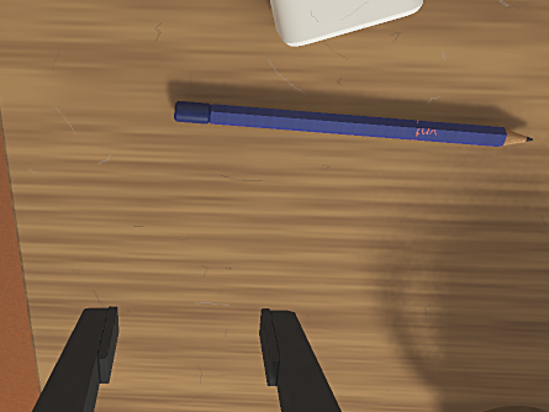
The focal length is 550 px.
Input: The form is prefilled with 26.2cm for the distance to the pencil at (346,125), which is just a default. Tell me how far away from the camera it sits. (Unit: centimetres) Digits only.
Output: 22
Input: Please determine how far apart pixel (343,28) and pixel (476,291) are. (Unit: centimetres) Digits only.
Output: 15.4
